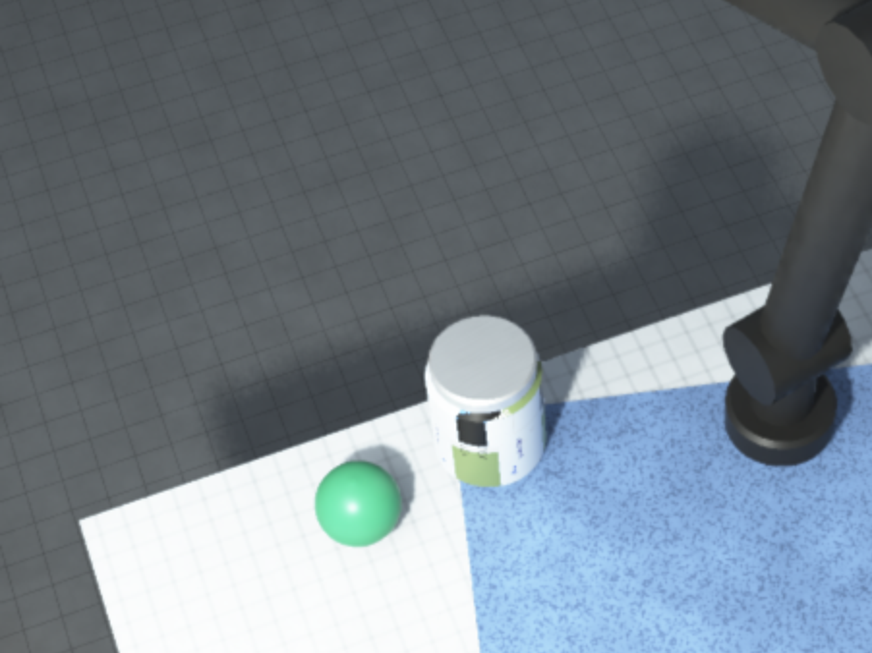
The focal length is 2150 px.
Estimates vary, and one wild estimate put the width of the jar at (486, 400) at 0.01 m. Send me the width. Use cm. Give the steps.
Distance ≈ 162.5 cm
Edge pixels: (429, 404), (541, 397)
Apparent span = sqrt((541 - 429)^2 + (404 - 397)^2) = 112 px
Actual span = distance * apparent span / focal length = 162.5 * 112 / 2150 = 8.5 cm
